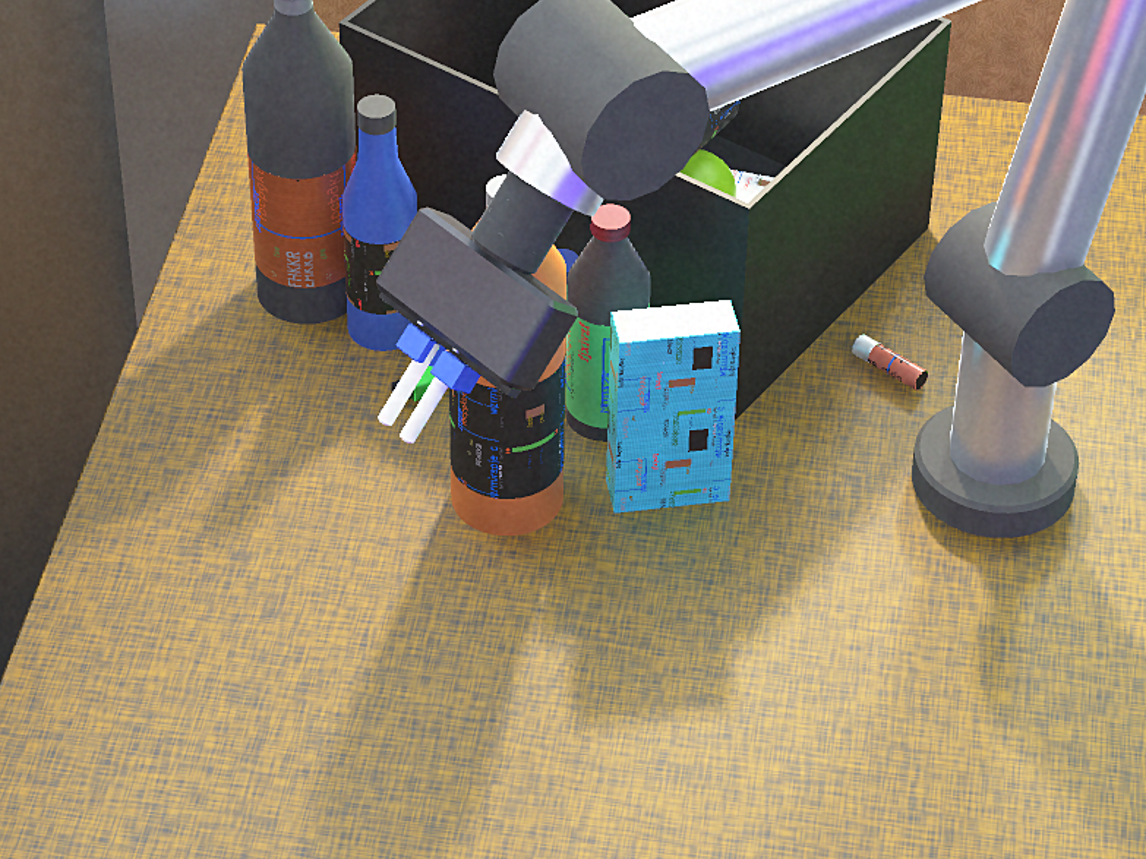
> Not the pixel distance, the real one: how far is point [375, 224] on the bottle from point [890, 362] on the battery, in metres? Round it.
0.4 m
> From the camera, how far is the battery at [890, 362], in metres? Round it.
2.6 m
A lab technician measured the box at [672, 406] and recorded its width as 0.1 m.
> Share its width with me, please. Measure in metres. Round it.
0.1 m
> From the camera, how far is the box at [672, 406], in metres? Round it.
2.5 m
